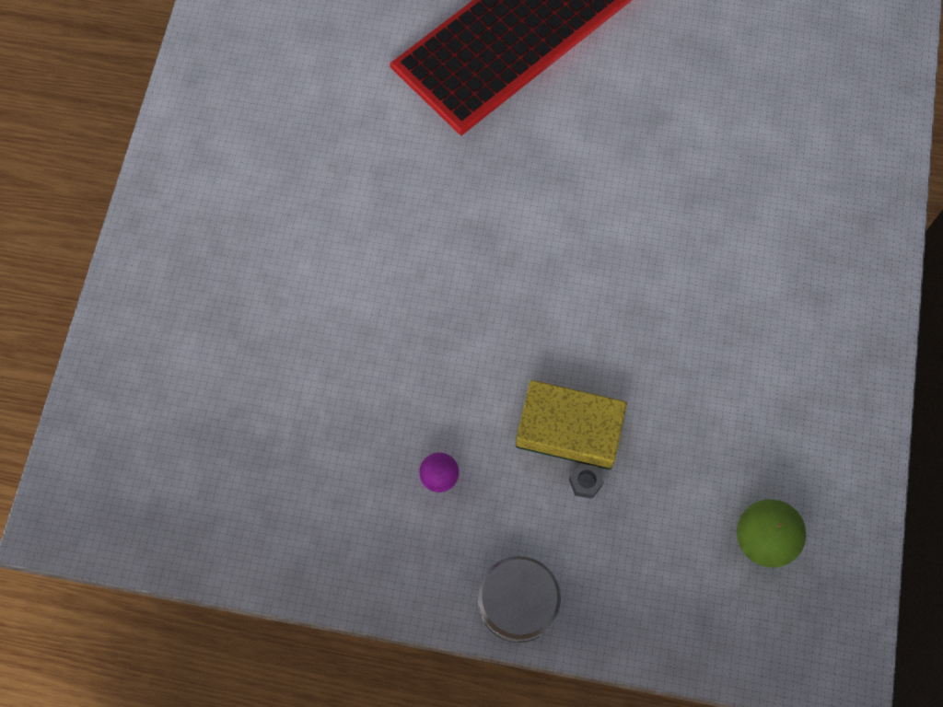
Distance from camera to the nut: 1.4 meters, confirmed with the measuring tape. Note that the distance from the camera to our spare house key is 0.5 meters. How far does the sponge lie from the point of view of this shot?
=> It's 1.4 meters away.
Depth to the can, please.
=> Depth: 1.3 meters.
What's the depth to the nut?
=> 1.4 meters.
